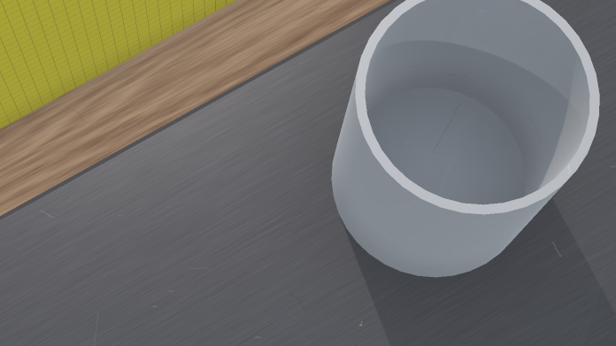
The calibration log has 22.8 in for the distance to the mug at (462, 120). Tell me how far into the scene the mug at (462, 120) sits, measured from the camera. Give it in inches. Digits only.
22.8
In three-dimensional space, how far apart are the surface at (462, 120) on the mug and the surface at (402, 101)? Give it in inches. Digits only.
0.9
